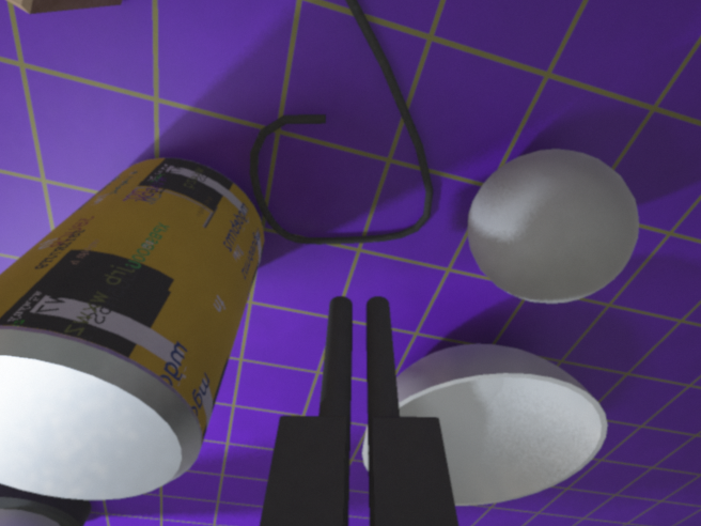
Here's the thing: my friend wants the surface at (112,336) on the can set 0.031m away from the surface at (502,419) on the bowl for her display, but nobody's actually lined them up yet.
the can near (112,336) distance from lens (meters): 0.094
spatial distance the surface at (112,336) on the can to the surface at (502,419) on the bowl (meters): 0.257
